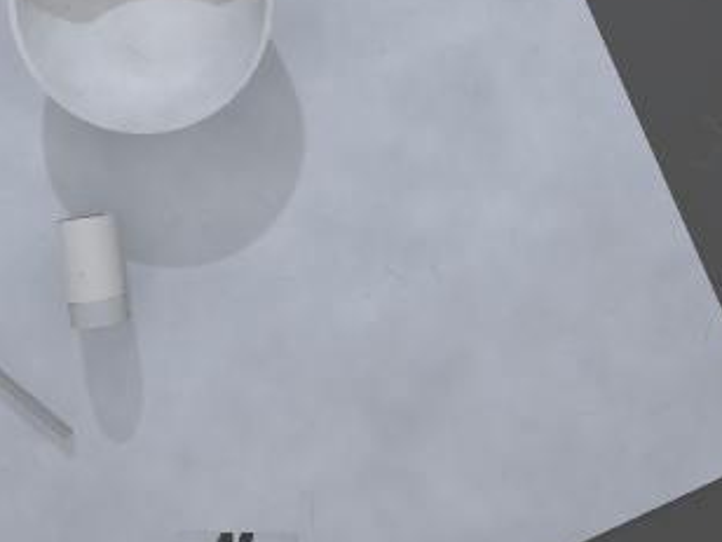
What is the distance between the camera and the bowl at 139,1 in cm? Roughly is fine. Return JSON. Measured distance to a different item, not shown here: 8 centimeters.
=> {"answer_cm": 41}
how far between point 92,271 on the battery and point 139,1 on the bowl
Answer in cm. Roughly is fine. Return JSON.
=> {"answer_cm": 13}
